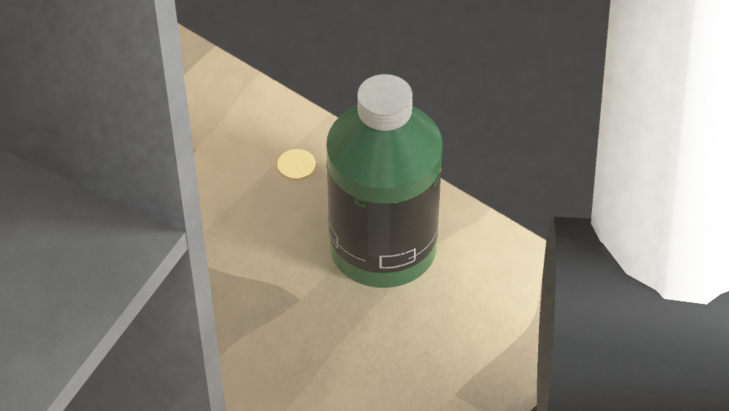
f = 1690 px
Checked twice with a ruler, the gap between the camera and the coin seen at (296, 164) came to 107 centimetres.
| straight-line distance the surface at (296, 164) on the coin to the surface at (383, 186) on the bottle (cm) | 14 |
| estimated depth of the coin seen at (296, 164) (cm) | 107 |
